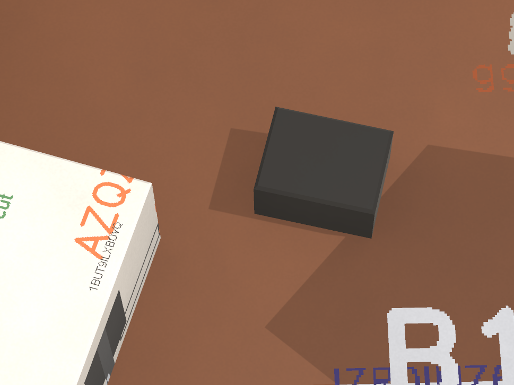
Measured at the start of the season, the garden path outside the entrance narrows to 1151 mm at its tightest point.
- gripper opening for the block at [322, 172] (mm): 35
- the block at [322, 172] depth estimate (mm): 451
